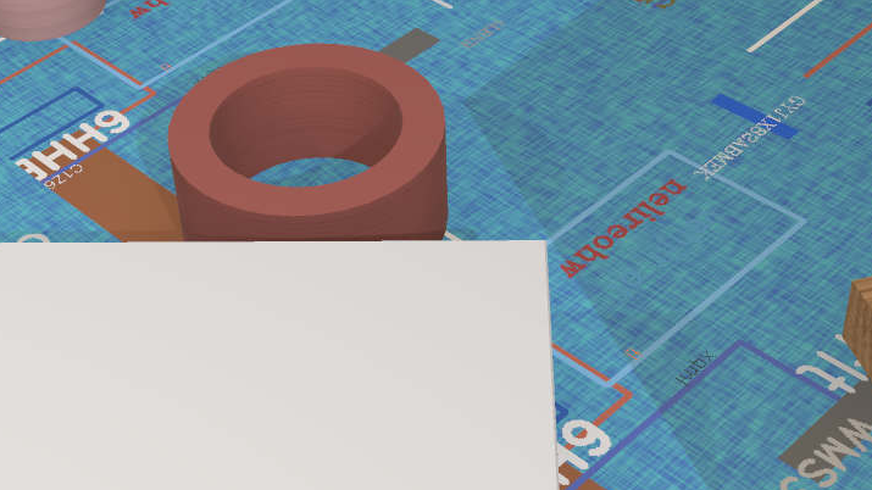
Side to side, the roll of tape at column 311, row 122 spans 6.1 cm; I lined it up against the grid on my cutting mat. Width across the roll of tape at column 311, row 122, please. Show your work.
True size ≈ 6.1 cm (from the question)
So the width is 6.1 cm.
